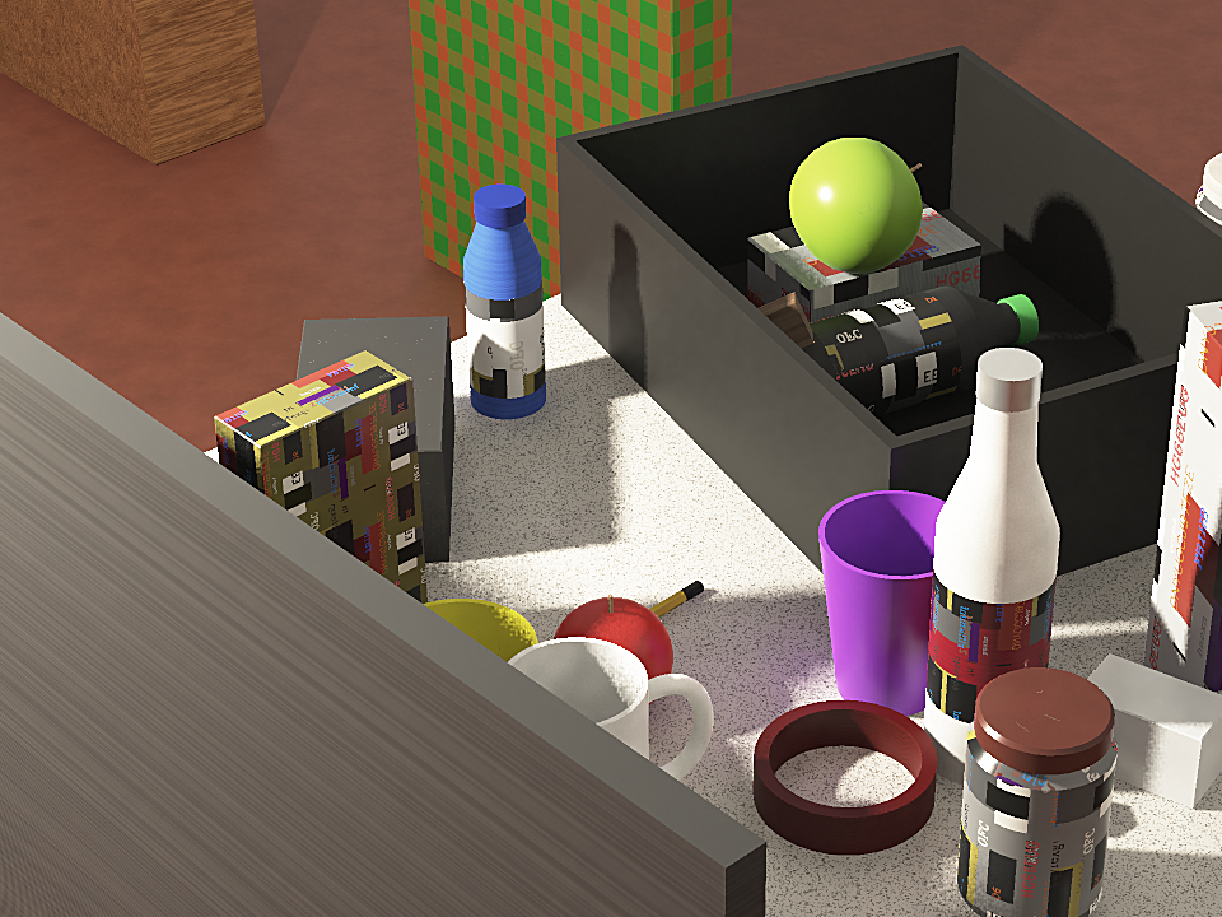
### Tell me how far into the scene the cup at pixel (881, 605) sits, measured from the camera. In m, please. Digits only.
1.36

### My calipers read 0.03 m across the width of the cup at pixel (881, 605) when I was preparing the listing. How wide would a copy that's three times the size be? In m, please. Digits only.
0.09

